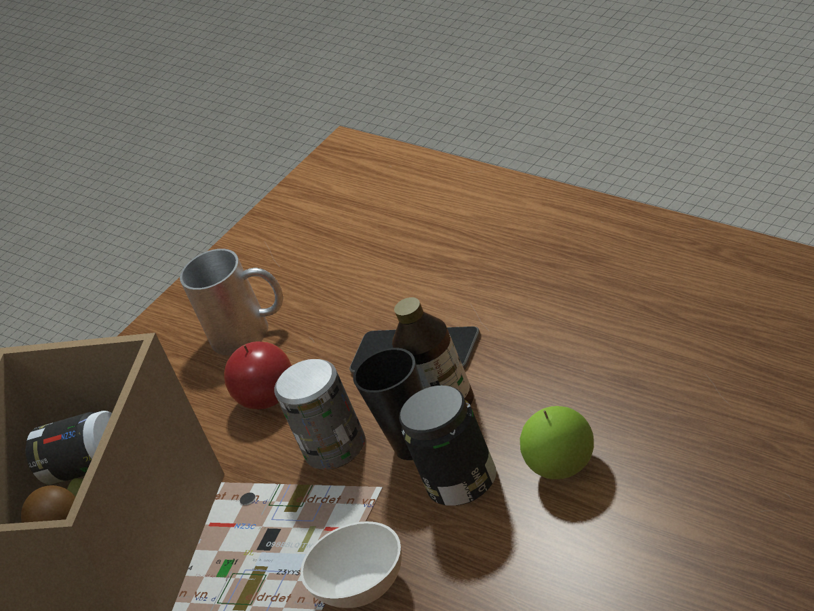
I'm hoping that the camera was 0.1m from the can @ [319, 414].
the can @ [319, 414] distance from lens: 3.17m
